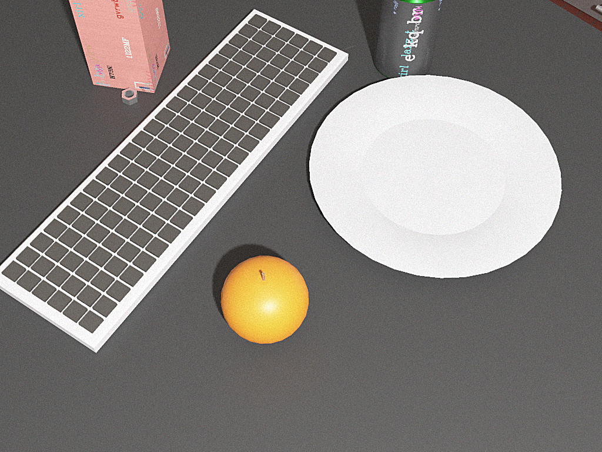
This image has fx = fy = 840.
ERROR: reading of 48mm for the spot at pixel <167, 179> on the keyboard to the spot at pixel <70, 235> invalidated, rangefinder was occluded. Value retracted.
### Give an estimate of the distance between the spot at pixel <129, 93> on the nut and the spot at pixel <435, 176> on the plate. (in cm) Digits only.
34.6

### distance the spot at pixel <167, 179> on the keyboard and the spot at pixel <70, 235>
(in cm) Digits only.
11

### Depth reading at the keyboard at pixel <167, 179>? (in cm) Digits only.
84.8

